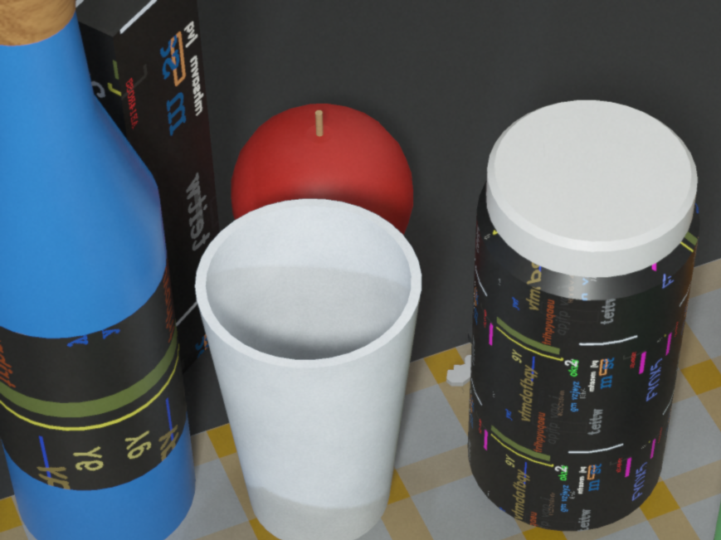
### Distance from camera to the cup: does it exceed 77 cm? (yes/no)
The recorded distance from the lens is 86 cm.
yes

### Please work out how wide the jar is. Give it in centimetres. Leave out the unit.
9

